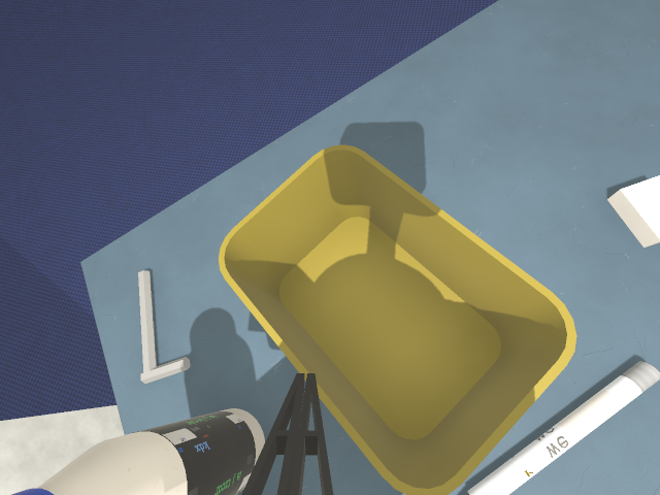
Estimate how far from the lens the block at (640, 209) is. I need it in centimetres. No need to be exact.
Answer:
19 cm.
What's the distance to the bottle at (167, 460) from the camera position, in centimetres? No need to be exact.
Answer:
12 cm.
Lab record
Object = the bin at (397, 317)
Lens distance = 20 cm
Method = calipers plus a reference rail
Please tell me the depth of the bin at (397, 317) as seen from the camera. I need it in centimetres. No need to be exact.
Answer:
20 cm.
